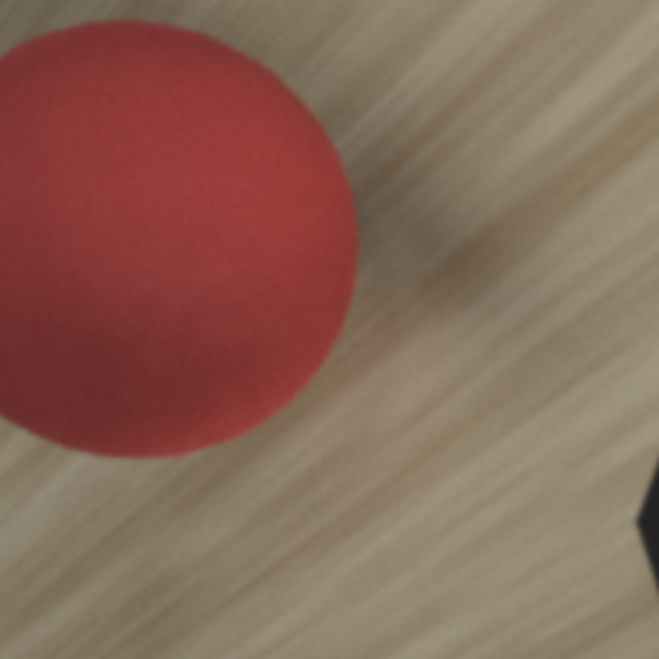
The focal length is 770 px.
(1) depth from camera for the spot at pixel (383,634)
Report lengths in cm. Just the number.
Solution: 14.5
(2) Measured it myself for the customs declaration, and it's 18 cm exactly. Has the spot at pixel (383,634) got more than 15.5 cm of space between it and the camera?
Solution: Yep
